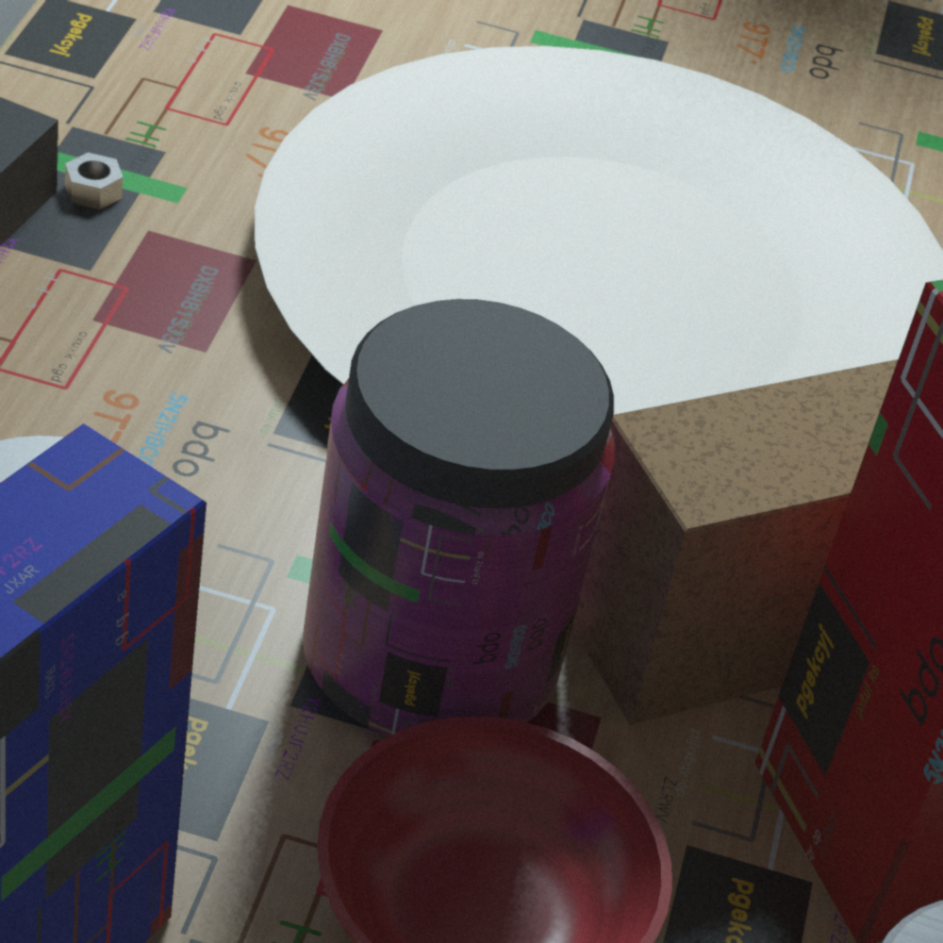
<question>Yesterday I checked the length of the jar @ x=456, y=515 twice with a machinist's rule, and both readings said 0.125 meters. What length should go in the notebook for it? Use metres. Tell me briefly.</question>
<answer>Using the given value, 0.125 meters.</answer>
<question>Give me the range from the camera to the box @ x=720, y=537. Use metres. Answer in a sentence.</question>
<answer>That's 0.666 meters.</answer>
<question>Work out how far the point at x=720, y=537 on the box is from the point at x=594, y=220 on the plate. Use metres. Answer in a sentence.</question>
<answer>It comes to 0.259 meters.</answer>
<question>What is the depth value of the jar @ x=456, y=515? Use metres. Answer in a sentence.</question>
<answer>That's 0.63 meters.</answer>
